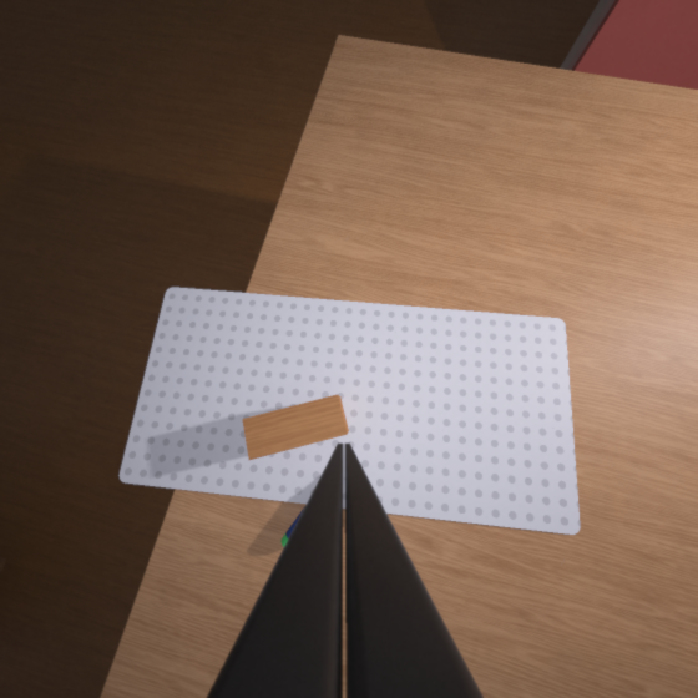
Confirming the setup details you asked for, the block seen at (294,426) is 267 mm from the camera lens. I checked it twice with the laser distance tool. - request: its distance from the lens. 267 mm.
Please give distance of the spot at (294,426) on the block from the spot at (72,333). About 1557 mm.
